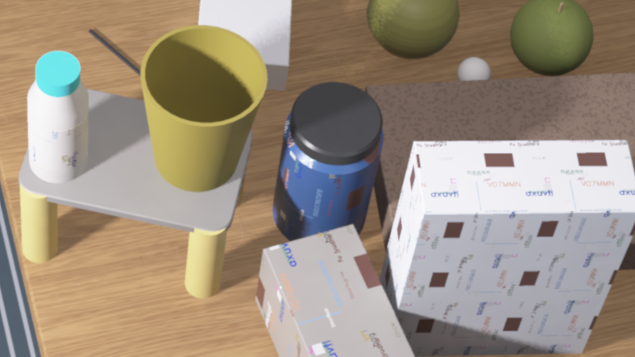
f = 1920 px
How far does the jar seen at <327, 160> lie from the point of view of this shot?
4.5 feet
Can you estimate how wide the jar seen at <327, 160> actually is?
0.2 feet
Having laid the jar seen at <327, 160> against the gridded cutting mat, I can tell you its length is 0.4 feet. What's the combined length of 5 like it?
2 feet
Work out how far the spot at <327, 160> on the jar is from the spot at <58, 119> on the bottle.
0.7 feet
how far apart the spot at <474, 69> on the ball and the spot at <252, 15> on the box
0.6 feet
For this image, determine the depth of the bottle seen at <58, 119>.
4.4 feet
